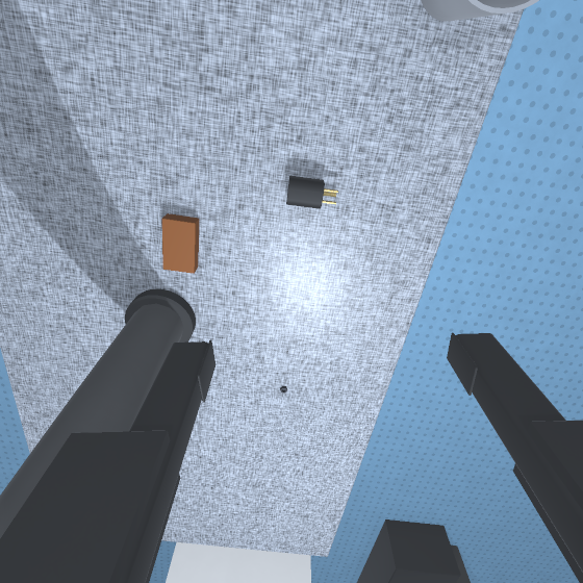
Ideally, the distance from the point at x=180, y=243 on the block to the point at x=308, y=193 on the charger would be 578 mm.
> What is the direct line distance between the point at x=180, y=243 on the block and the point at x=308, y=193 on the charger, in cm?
Around 16.1 cm.
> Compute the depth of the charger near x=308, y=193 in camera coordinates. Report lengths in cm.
Around 38.6 cm.
